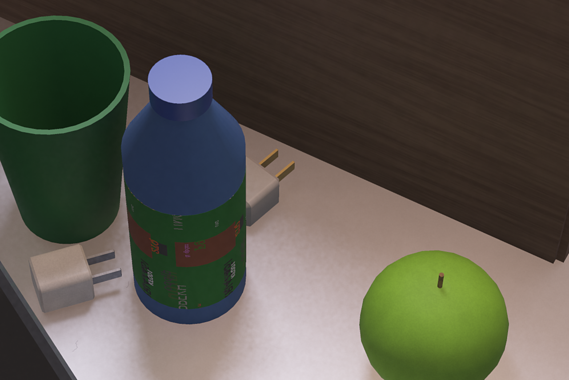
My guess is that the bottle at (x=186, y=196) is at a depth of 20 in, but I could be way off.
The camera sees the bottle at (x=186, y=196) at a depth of 32.3 in.
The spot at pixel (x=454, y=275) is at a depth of 33.5 in.
